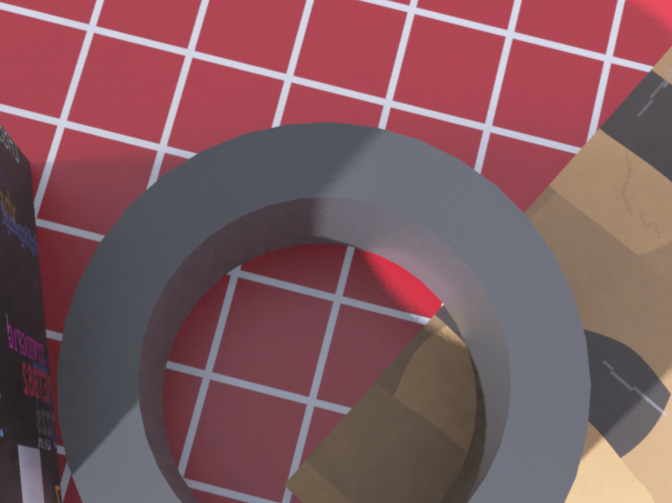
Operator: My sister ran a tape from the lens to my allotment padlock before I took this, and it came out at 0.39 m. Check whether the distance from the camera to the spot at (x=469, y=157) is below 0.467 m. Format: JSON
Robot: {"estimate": true}
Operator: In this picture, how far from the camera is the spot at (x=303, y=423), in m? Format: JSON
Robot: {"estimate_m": 0.298}
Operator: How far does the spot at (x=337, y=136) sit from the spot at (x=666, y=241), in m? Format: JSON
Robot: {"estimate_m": 0.097}
